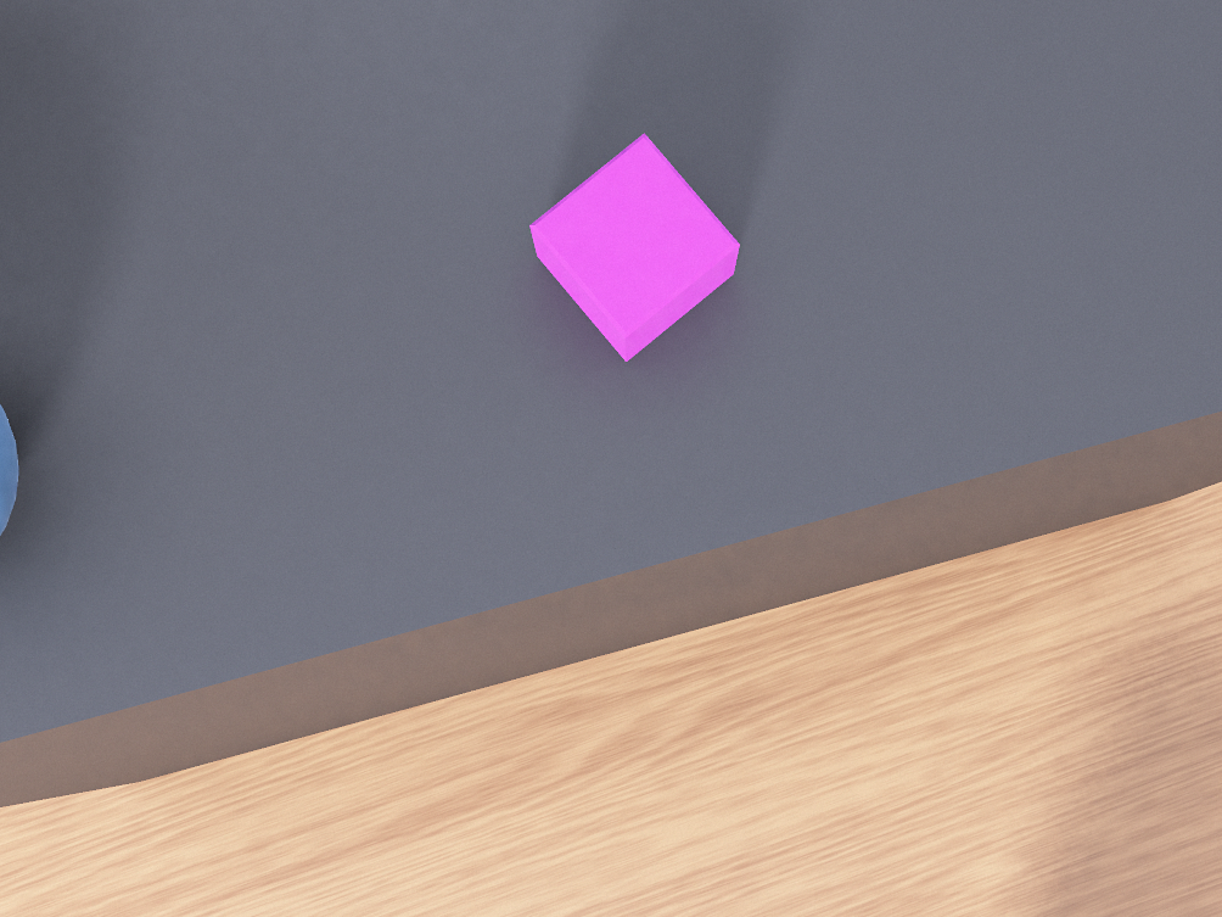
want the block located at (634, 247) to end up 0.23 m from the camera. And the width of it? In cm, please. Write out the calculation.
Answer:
Distance from the camera ≈ 28.8 cm
Edge pixels: (573, 298), (697, 195)
Apparent size = √((697 - 573)² + (298 - 195)²) = 161 px
Focal length ≈ 1950 px
Real size = distance from the camera · apparent size / focal length = 28.8 · 161 / 1950 = 2.4 cm
